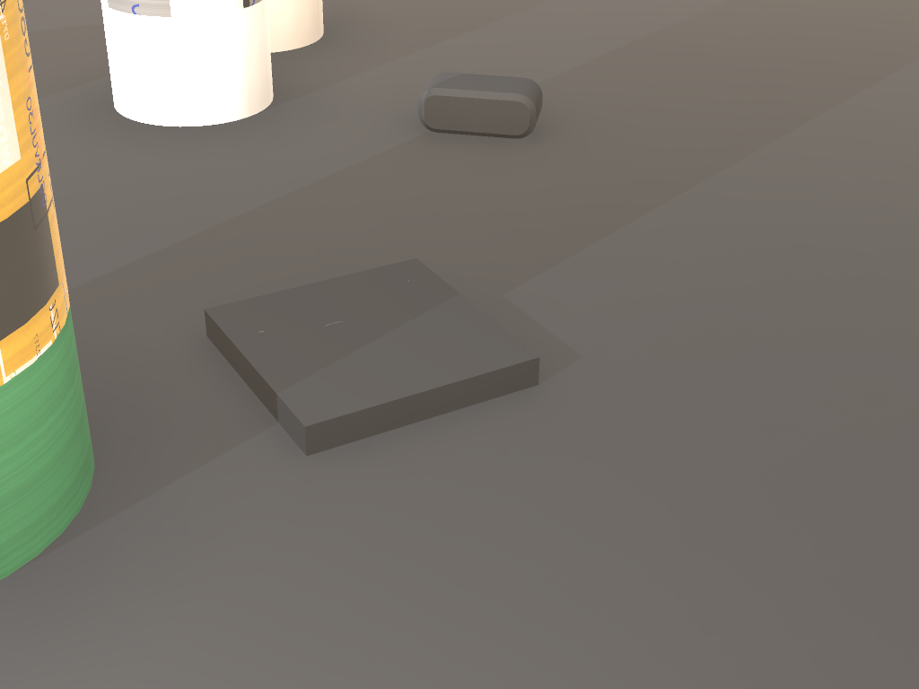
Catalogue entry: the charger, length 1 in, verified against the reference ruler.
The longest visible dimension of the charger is 1 in.
